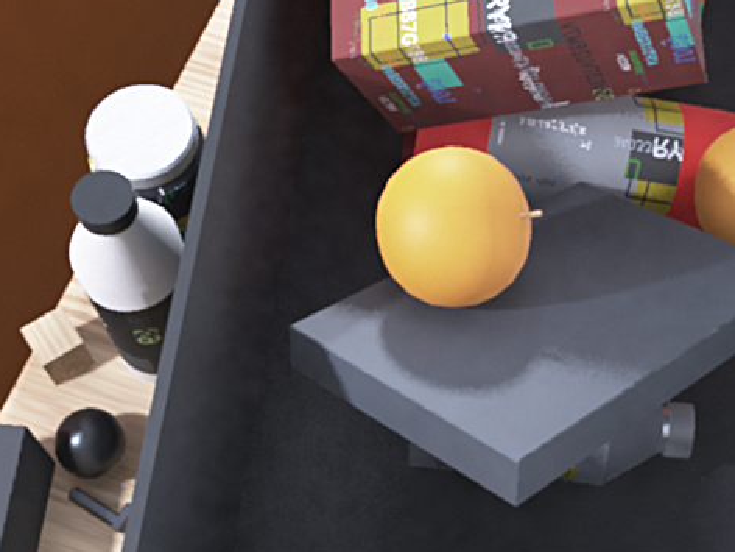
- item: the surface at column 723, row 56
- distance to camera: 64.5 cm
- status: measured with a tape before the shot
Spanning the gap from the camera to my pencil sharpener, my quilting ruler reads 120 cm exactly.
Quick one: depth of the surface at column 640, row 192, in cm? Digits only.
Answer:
56
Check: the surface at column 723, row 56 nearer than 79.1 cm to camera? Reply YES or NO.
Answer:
YES
